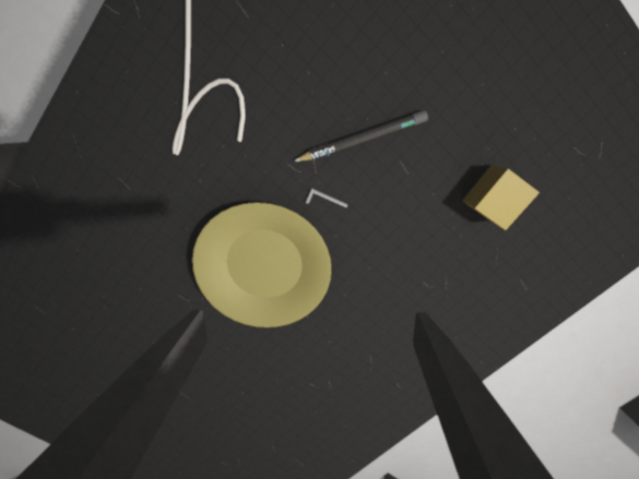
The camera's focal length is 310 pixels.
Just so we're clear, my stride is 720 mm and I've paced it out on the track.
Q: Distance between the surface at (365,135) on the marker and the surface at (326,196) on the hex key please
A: 80 mm
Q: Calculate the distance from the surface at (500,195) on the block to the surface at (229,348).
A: 396 mm
